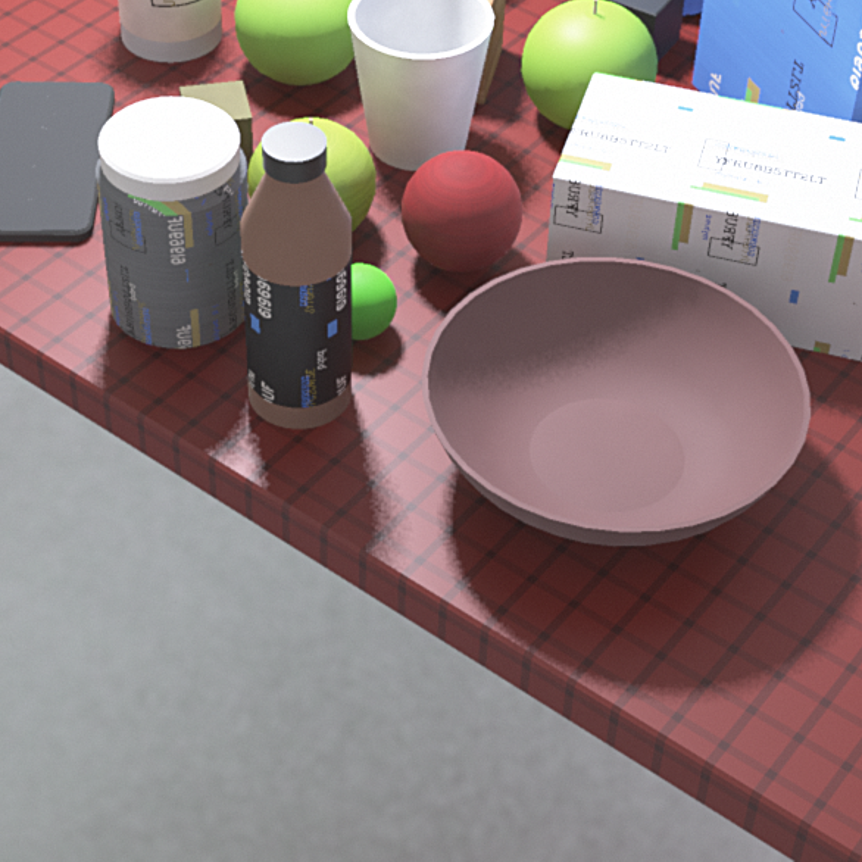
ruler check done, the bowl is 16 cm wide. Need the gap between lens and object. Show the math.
Actual span: about 16.0 cm (as stated)
Edge pixels: (424, 401), (809, 401)
Span in the image = 809 - 424 = 385 px
Focal length: about 1980 px
Depth = focal length * actual span / span in the image = 1980 * 16.0 / 385 = 82.3 cm
